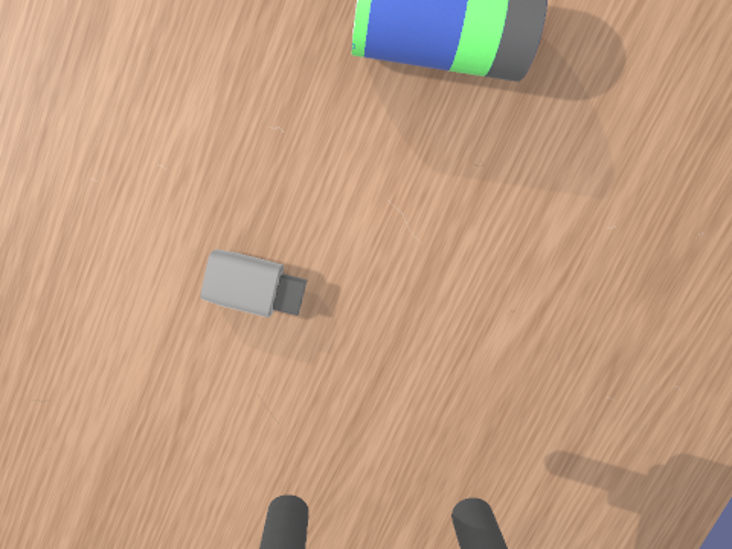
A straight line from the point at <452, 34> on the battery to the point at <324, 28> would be 4.4 cm long.
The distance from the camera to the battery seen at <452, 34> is 14.8 cm.
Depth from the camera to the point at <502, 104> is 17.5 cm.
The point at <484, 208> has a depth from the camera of 18.1 cm.
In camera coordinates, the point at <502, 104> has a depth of 17.5 cm.
